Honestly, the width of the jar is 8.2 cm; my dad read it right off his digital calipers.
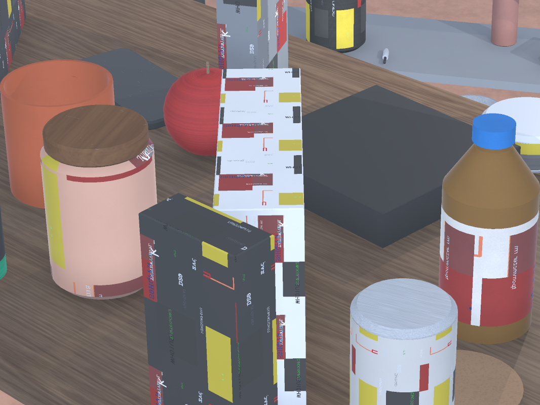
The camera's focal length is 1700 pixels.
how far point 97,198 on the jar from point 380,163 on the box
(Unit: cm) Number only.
27.1

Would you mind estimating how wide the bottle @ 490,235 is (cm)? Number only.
6.7

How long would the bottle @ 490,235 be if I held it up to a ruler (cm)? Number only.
16.7

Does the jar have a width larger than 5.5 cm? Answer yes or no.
Yes.

